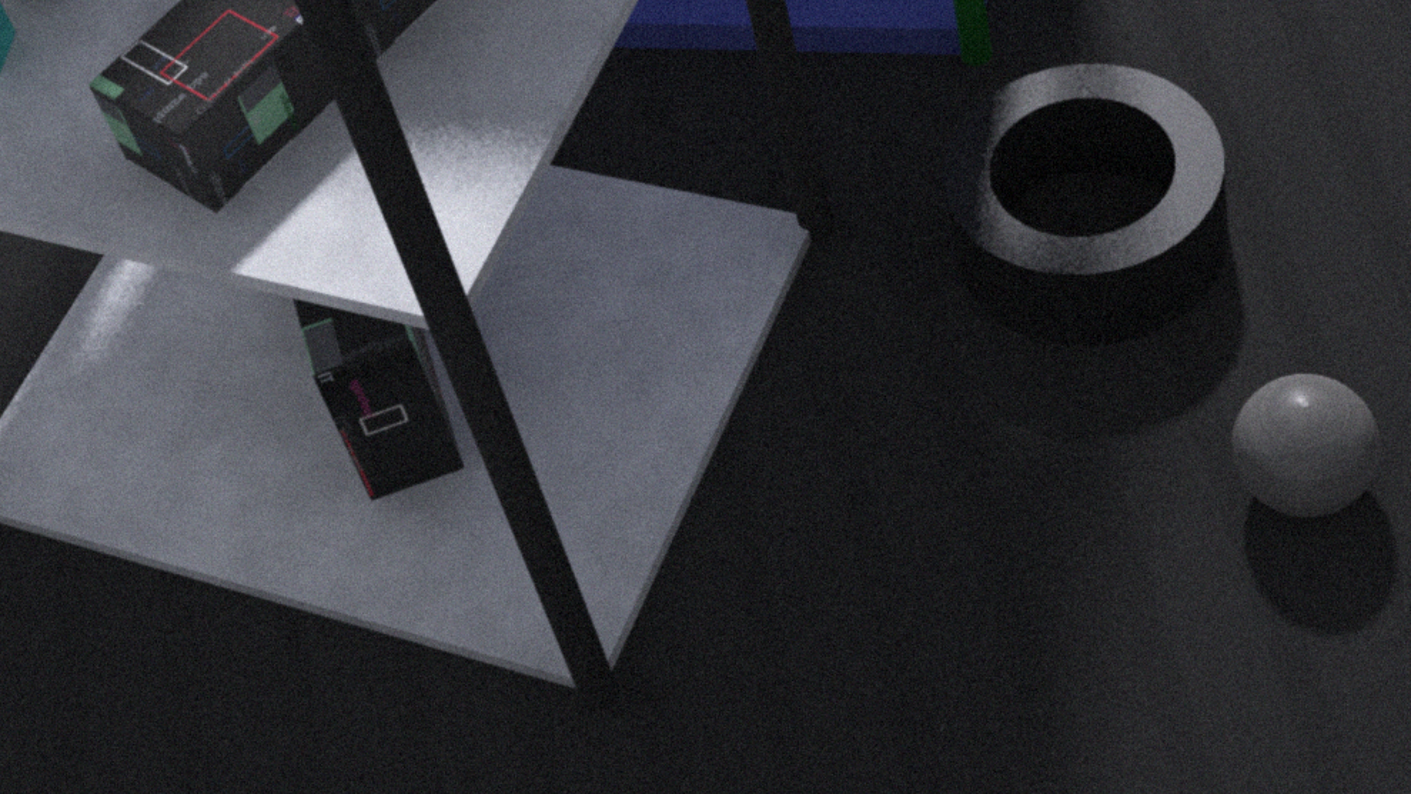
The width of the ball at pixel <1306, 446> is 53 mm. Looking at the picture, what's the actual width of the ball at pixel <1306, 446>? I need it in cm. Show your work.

Actual size ≈ 5.3 cm (as stated)
So the width is 5.3 cm.
